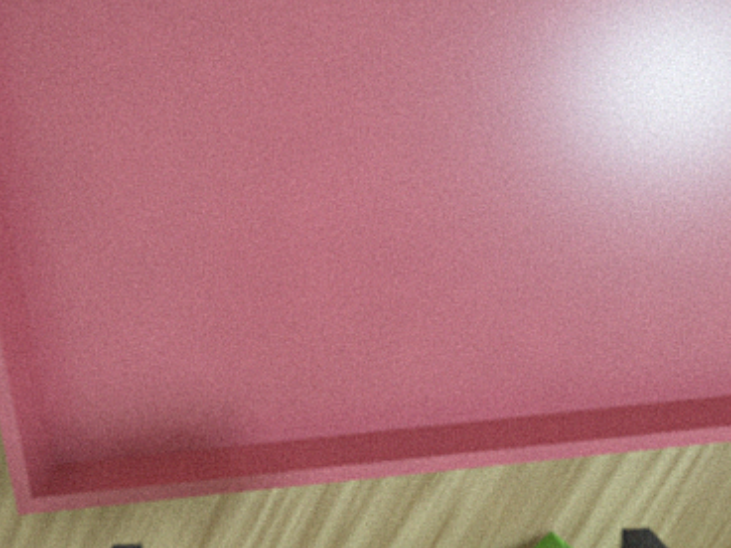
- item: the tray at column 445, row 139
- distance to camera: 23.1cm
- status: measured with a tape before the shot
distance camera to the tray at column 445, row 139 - 23.1cm
